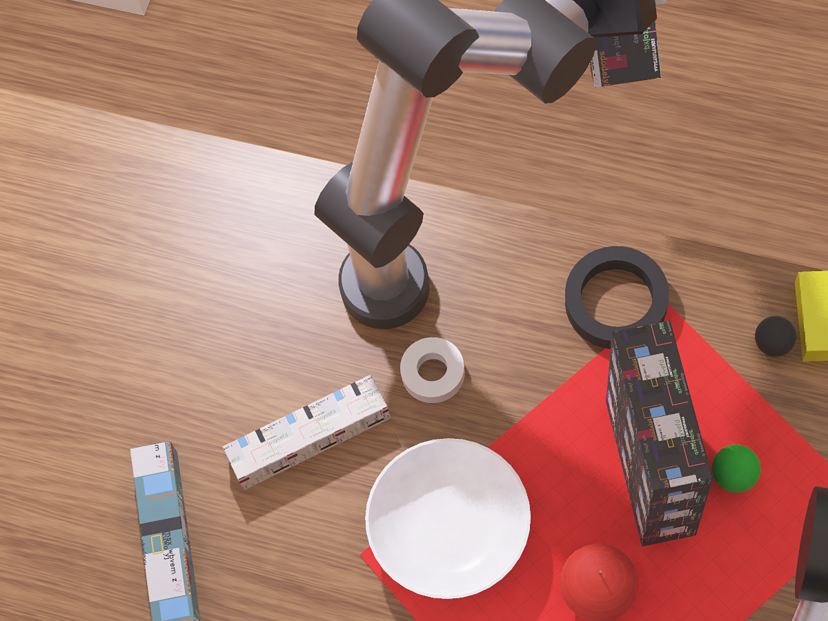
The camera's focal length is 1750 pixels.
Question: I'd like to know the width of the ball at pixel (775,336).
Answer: Approximately 0.04 m.

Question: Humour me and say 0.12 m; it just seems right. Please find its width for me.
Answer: It's about 0.04 m across.

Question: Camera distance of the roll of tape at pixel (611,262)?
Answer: Roughly 1.86 m.

